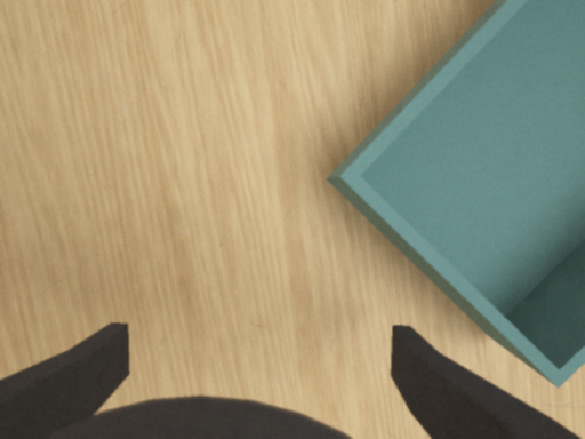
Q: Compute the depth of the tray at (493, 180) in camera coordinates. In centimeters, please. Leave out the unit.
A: 15.3
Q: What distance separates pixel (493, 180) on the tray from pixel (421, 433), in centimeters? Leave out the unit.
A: 11.9
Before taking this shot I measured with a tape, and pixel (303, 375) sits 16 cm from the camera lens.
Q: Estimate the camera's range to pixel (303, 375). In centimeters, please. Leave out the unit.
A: 16
